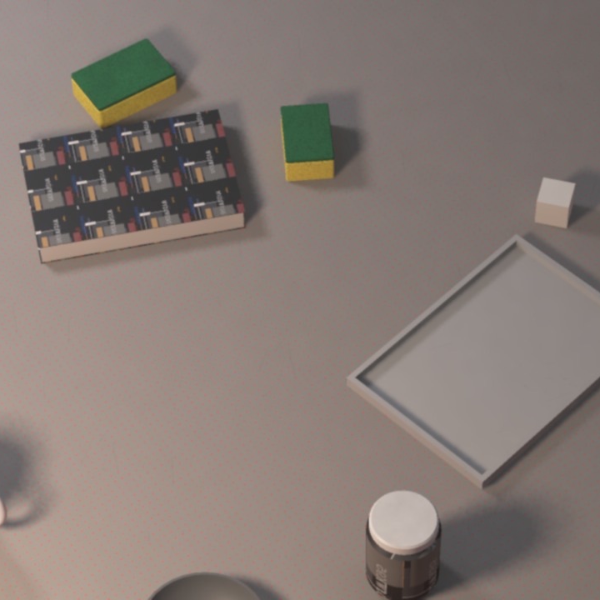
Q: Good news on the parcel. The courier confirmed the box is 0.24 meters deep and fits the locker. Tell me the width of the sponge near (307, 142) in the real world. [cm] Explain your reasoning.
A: Distance from the camera ≈ 299.1 cm
Edge pixels: (282, 144), (331, 139)
Size in the image = √((331 - 282)² + (144 - 139)²) = 49 px
Focal length ≈ 2470 px
Physical size = distance from the camera × size in the image / focal length = 299.1 × 49 / 2470 = 5.9 cm
